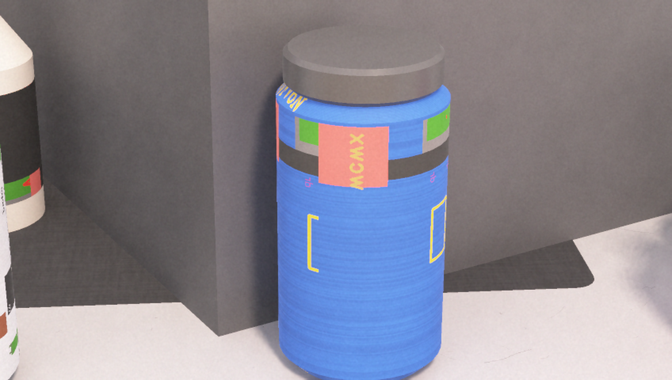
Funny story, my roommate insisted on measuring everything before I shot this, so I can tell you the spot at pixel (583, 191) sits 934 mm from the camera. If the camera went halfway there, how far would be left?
It works out to 467 mm.

